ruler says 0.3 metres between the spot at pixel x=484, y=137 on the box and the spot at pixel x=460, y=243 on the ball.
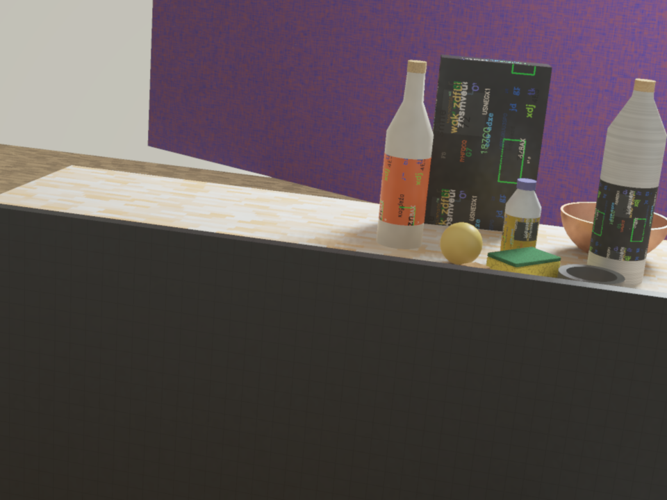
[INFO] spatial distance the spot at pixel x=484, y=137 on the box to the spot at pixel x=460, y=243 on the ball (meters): 0.3
